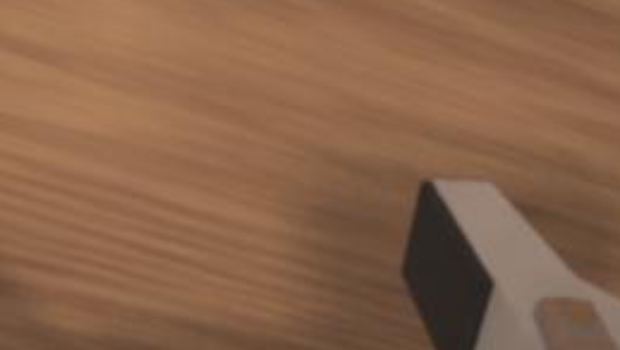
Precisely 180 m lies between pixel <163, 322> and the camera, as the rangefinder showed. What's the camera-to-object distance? I think there's been a mix-up: it looks like 184 millimeters, not 180 m.
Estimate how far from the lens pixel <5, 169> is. 151 millimeters or so.
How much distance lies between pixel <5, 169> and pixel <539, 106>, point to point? I get 117 millimeters.
